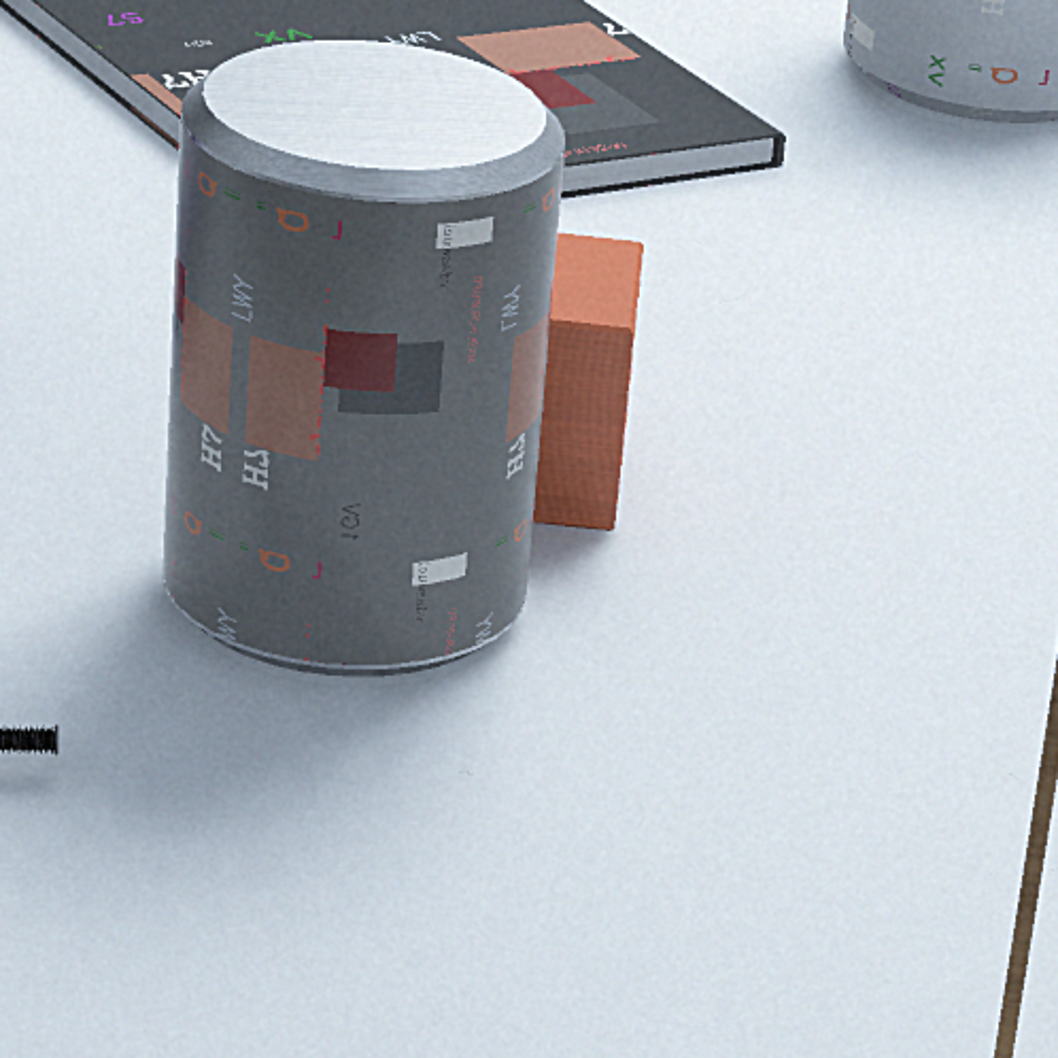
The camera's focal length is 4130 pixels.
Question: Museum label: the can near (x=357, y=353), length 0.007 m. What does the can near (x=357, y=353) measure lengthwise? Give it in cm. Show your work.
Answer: 0.007 m can't be right, so I'll go by the picture.
Distance ~ 82.4 cm
Edges: (334, 675), (379, 43)
Size in pixels = sqrt((379 - 334)**2 + (675 - 43)**2) = 634 px
Real size = distance * size in pixels / focal length = 82.4 * 634 / 4130 = 12.6 cm
